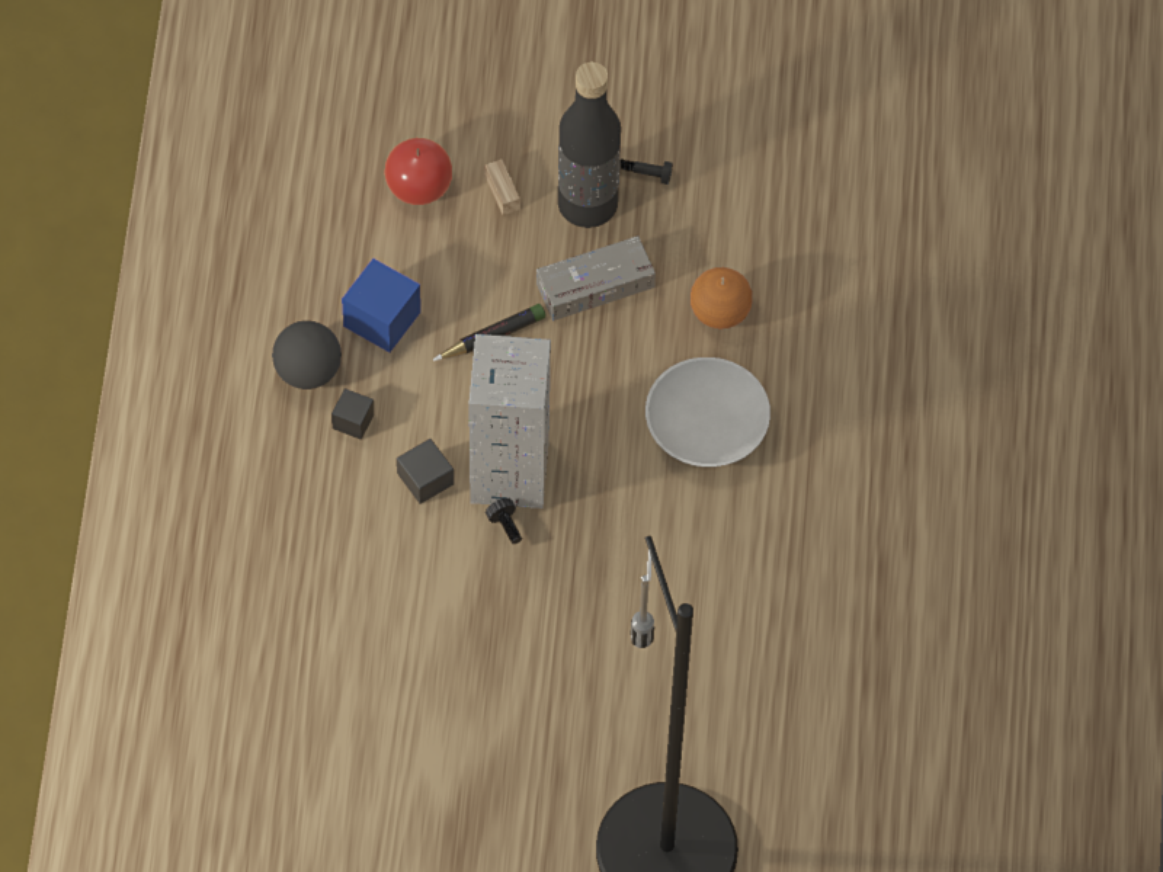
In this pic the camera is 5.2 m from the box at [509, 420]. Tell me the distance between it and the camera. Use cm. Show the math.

Distance from the camera = 520.0 cm, as given
Answer: 520.0 cm
